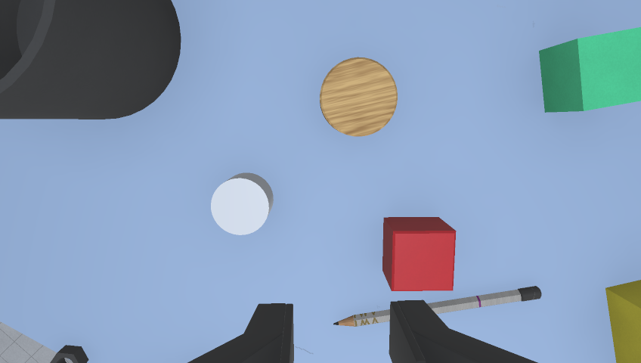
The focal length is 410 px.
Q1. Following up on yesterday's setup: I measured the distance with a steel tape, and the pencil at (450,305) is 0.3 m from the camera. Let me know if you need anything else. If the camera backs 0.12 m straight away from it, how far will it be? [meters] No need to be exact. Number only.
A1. 0.42

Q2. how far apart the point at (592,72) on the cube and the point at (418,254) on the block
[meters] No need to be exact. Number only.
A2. 0.15

